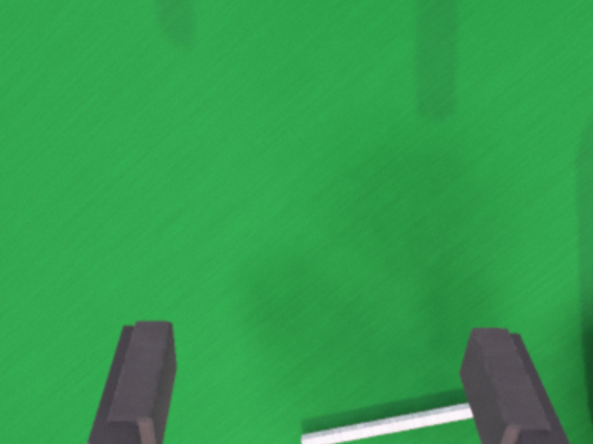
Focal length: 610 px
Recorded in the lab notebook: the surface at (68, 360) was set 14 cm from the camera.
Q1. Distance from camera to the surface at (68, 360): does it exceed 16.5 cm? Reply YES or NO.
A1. NO

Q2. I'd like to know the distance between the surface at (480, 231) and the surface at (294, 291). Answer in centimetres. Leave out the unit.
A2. 4

